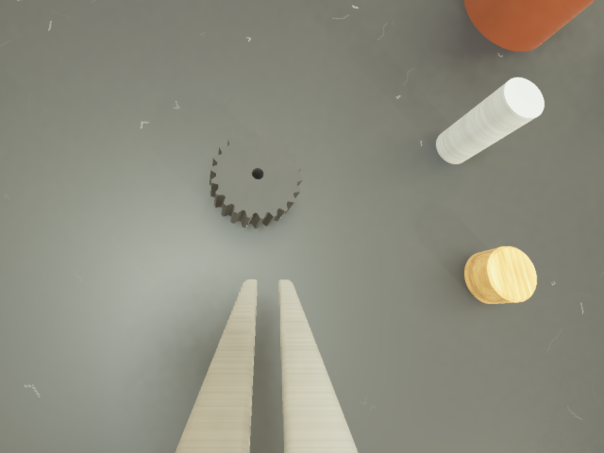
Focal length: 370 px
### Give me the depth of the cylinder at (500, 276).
21.4 cm

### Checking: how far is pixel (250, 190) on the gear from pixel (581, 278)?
22.2 cm

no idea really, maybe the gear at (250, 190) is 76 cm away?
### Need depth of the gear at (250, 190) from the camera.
18.8 cm

